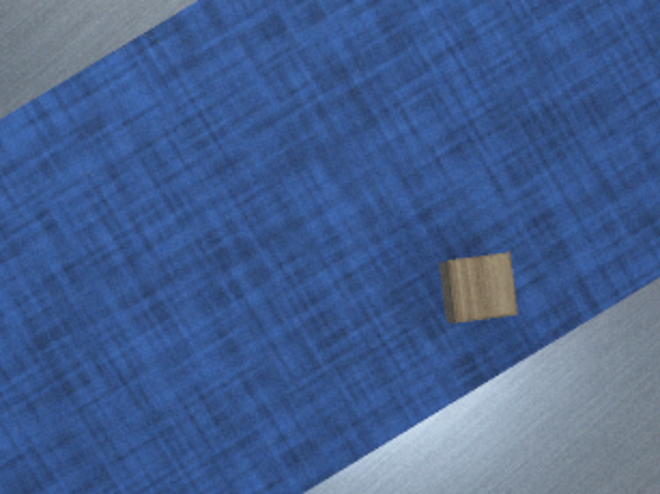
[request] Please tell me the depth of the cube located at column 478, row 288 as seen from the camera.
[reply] 41.5 centimetres
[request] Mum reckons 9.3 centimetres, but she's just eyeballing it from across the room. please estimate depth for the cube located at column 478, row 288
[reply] 41.5 centimetres
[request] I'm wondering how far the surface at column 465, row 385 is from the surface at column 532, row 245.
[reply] 7.7 centimetres
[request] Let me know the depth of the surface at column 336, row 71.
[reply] 45 centimetres
